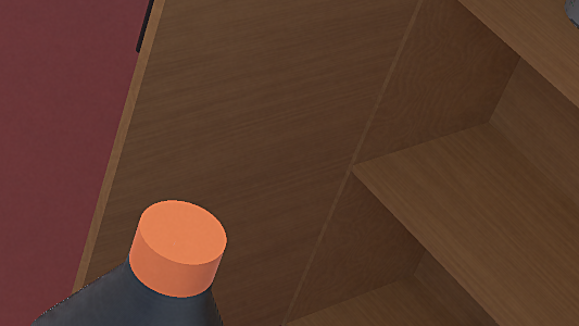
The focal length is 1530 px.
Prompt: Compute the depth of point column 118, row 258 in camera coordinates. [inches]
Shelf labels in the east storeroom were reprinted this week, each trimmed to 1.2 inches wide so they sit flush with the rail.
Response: 65

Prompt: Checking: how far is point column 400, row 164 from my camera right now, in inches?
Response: 72

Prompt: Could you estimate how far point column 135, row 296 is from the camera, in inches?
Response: 20

